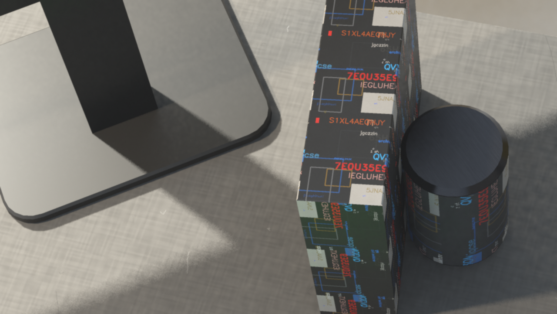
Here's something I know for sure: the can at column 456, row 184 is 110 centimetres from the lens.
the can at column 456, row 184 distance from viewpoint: 110 centimetres
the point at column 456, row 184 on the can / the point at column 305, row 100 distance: 21.2 centimetres
